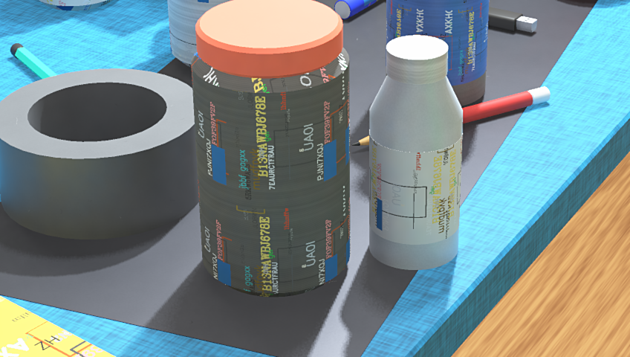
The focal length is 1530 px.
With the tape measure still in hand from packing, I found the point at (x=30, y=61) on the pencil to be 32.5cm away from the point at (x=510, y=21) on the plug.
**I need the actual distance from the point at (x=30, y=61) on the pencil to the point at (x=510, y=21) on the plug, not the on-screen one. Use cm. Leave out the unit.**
32.5

